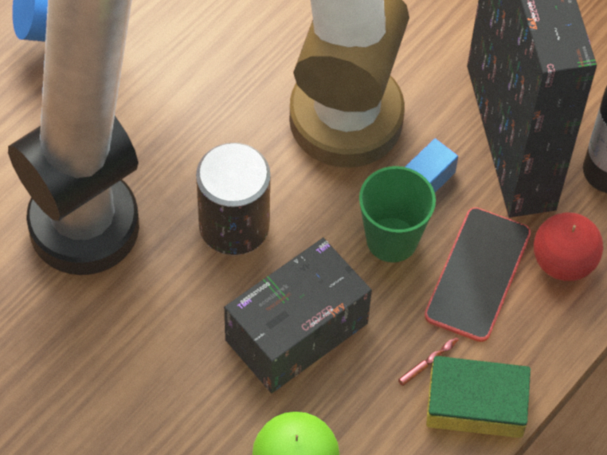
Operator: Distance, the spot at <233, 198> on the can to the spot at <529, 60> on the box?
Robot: I get 0.32 m.
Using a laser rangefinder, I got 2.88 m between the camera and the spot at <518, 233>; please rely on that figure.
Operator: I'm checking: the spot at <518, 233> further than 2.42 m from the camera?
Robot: Yes.
